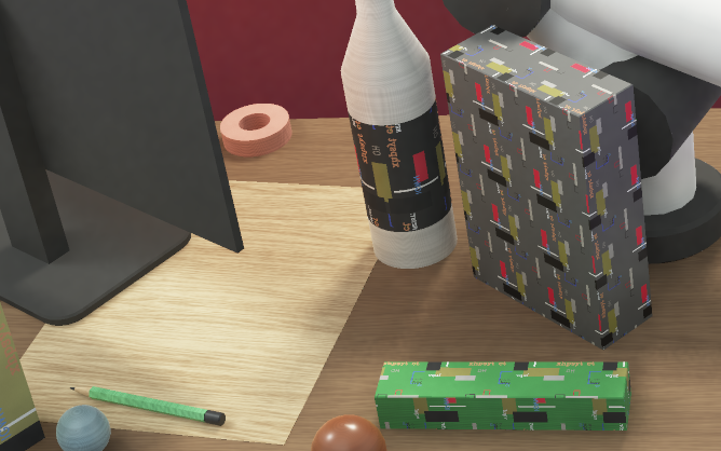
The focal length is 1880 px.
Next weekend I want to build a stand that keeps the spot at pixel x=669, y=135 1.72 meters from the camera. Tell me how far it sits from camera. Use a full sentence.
The spot at pixel x=669, y=135 is at a depth of 1.53 meters.
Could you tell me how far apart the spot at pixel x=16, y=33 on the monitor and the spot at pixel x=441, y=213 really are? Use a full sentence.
As the crow flies, the spot at pixel x=16, y=33 on the monitor to the spot at pixel x=441, y=213 is 0.39 meters.
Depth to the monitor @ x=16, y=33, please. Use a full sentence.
The scene depth at the monitor @ x=16, y=33 is 1.61 meters.
